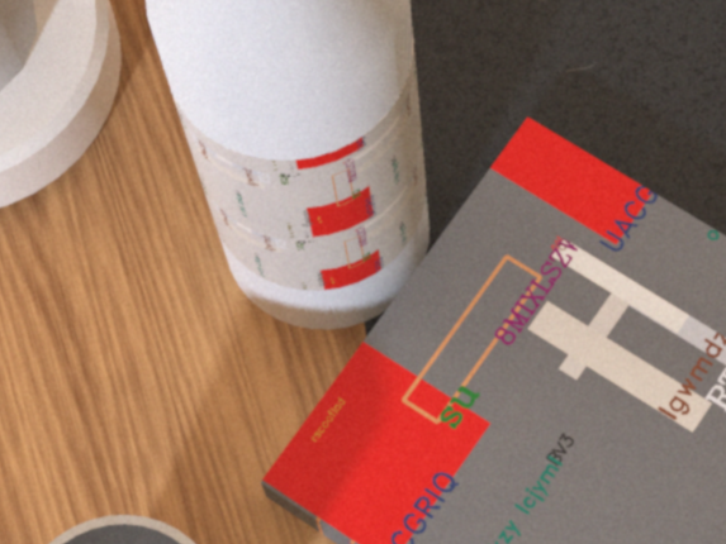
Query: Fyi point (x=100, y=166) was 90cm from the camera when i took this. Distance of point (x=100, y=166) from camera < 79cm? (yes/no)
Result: No
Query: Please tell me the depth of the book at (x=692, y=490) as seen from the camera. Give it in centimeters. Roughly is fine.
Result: 81
